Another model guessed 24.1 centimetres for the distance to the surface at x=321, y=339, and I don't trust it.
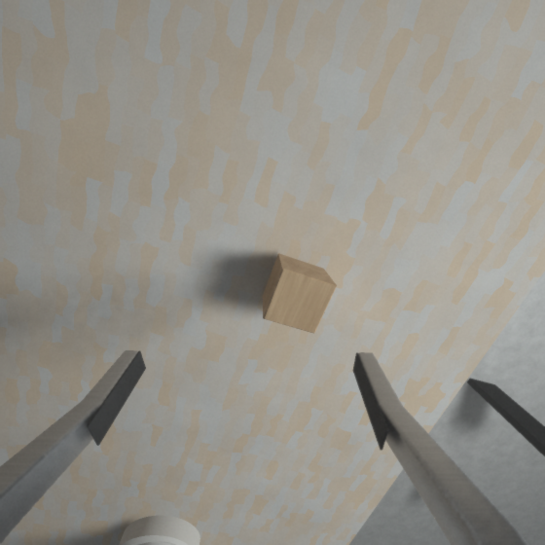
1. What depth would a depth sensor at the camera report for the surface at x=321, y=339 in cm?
21.2 centimetres.
